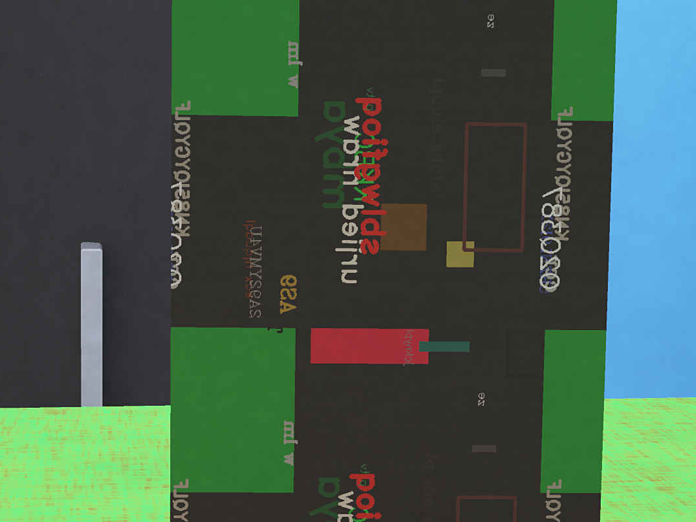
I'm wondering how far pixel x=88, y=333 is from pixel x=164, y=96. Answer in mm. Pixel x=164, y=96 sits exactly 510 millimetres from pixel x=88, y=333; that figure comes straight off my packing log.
510 millimetres

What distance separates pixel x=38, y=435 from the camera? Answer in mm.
about 652 millimetres

